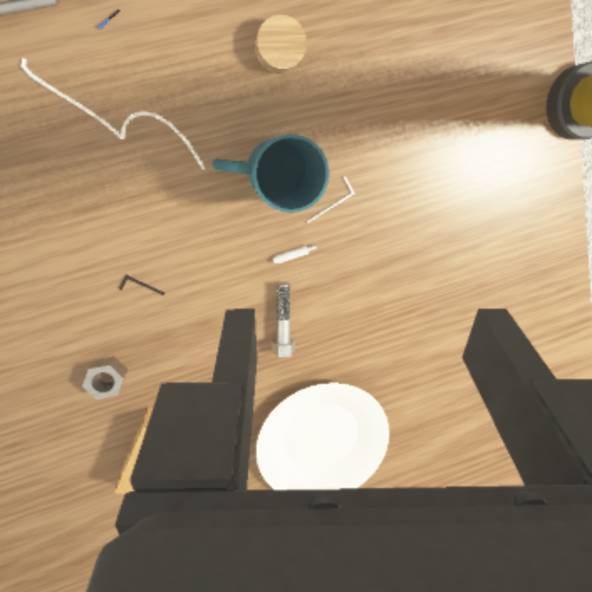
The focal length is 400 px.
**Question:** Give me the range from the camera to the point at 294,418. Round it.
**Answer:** 54 centimetres

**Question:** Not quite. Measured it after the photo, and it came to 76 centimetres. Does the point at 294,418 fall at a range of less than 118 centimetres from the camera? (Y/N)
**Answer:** Y

